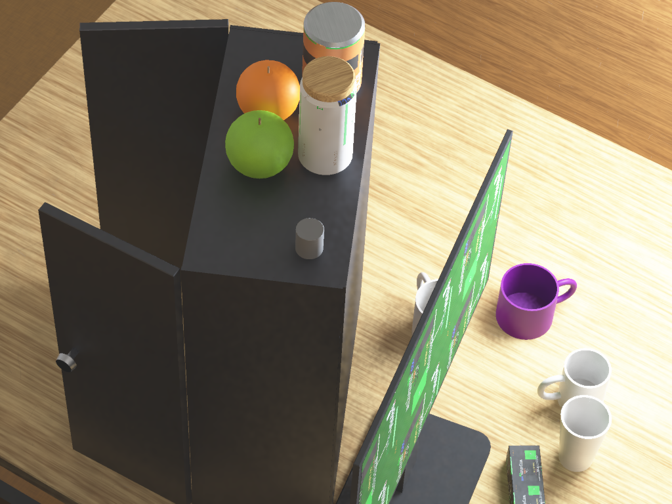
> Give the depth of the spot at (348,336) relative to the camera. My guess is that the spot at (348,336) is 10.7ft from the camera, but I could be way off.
8.4ft
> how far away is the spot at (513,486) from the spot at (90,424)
1.9ft
